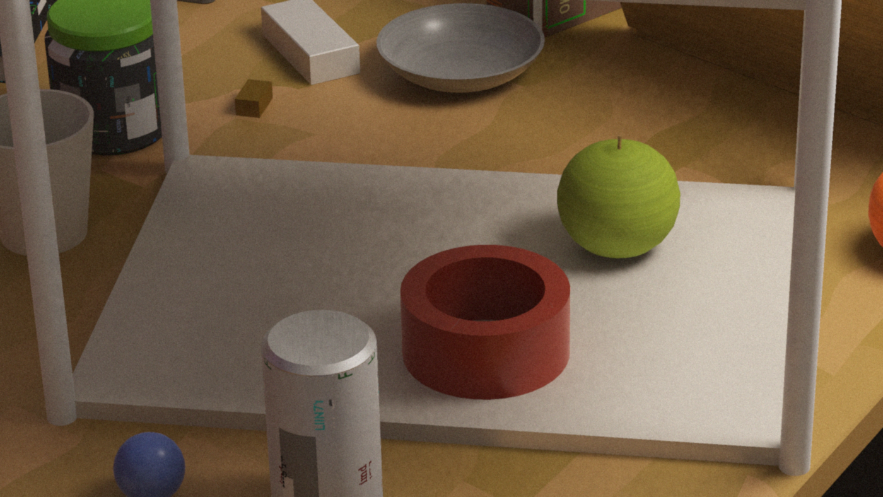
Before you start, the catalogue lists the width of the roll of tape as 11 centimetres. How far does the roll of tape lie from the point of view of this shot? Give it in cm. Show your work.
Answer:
Actual size ≈ 11.0 cm (from the question)
Endpoints: (401, 322), (569, 322)
Size in pixels = 569 − 401 = 168 px
Focal length ≈ 2560 px
Distance = focal length × actual size / size in pixels = 2560 × 11.0 / 168 = 167.6 cm
